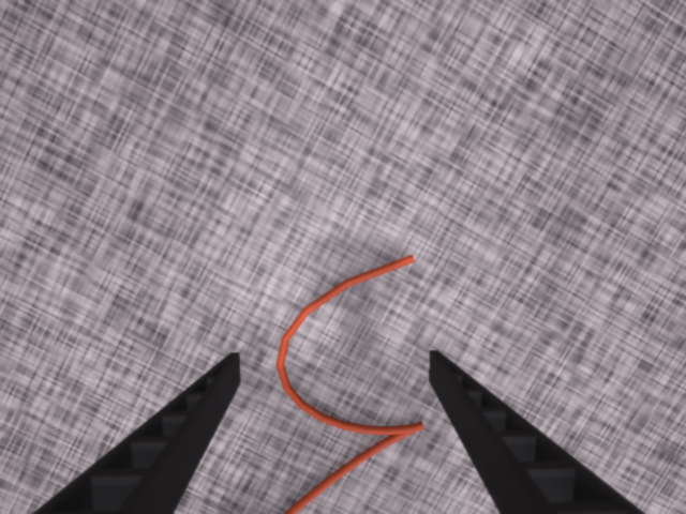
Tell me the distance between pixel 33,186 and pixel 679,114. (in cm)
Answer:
34.5 cm.
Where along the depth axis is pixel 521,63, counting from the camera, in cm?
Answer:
20.3 cm.
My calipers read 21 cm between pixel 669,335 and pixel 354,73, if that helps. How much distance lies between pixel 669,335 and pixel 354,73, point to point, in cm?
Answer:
21 cm.
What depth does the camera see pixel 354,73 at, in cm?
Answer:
18.5 cm.
